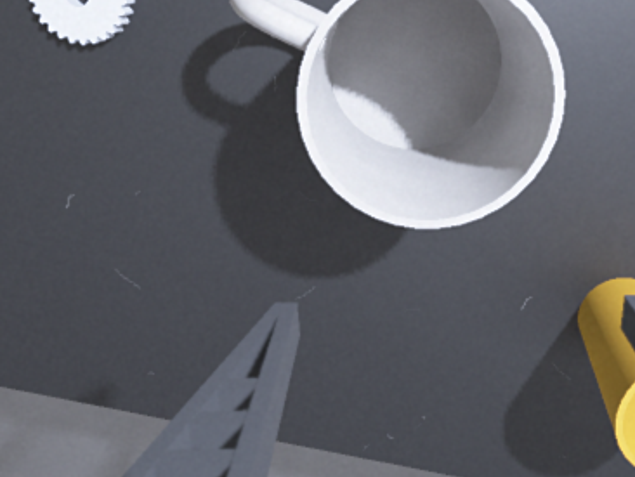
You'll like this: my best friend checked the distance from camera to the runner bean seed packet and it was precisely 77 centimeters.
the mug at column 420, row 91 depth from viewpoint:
30 centimeters
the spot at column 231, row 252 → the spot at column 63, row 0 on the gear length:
15 centimeters
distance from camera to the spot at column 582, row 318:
33 centimeters
